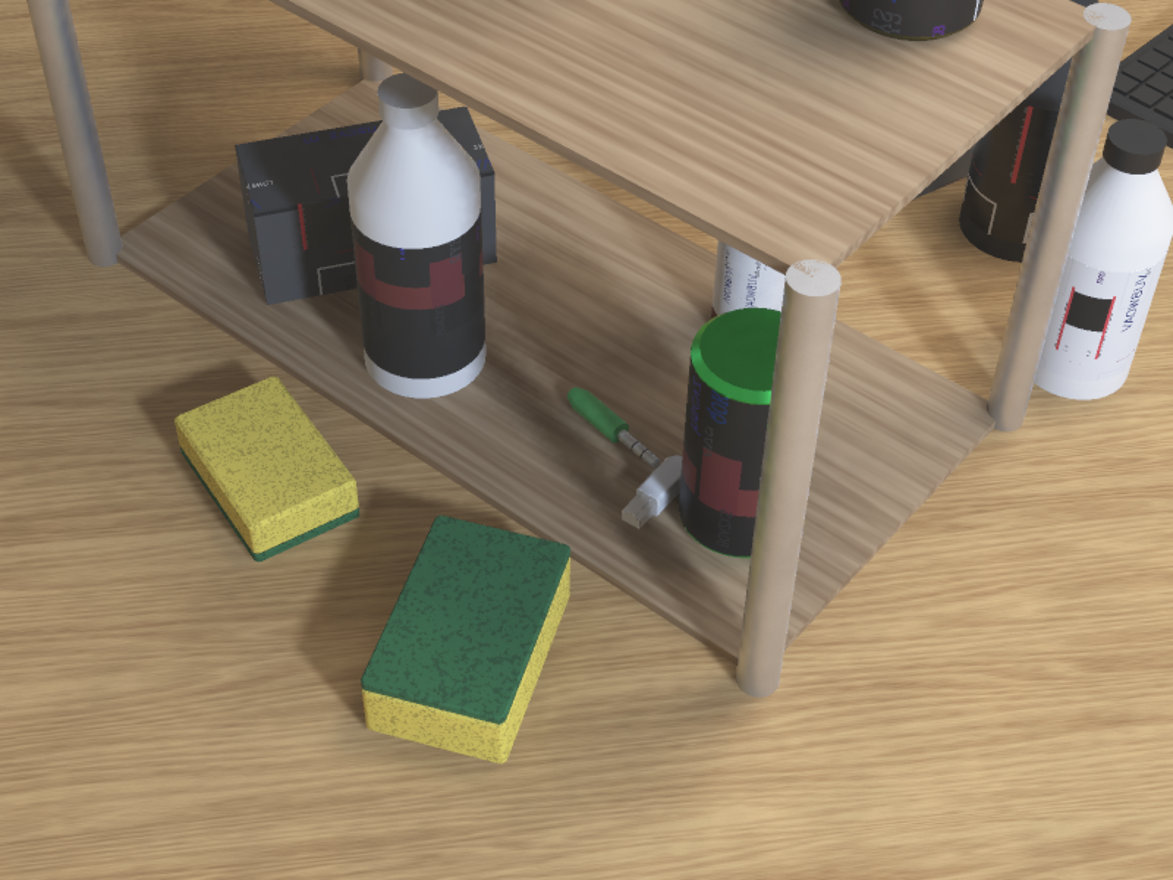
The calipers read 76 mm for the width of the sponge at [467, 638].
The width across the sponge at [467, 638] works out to 76 mm.
